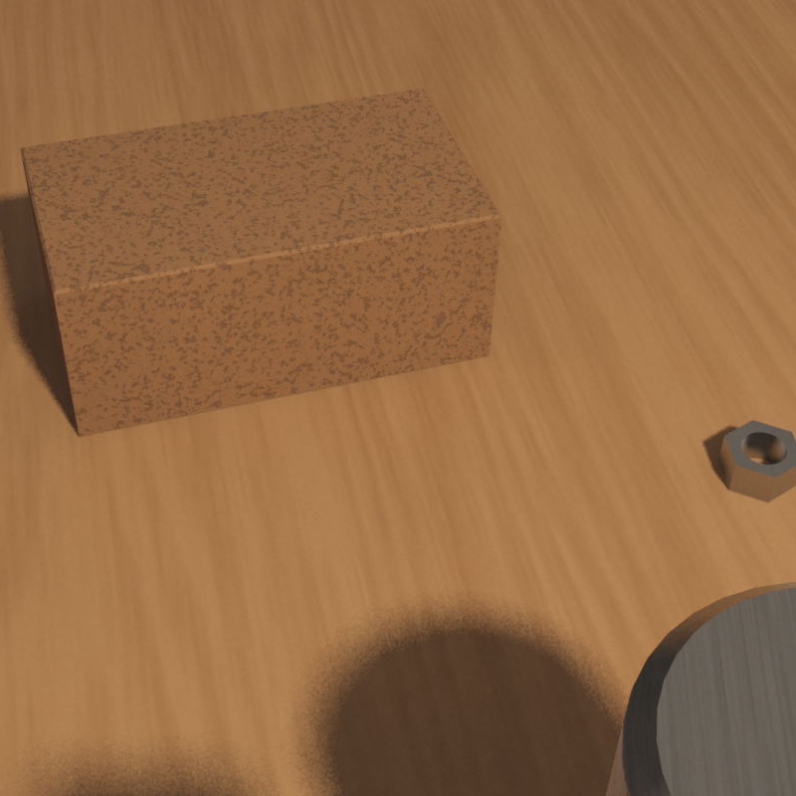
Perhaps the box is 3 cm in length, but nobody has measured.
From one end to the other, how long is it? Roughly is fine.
12 cm
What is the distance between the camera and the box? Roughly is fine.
38 cm
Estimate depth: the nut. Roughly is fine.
40 cm
